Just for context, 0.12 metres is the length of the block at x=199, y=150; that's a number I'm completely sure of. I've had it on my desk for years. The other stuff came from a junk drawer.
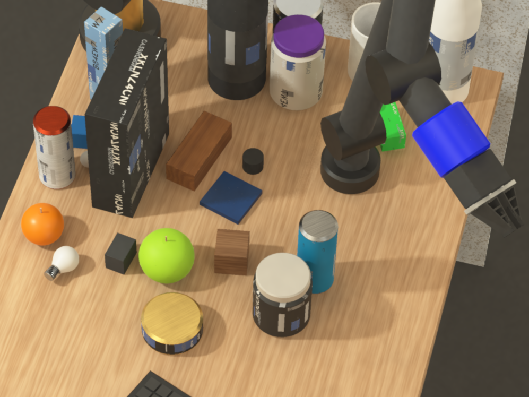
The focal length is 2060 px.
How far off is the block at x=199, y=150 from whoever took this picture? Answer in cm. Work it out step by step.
Physical size = 12.0 cm (your figure)
Endpoints: (176, 183), (221, 118)
Size in the image = √((221 − 176)² + (183 − 118)²) = 79 px
Distance from the camera = focal length × physical size / size in the image = 2060 × 12.0 / 79 = 312.9 cm
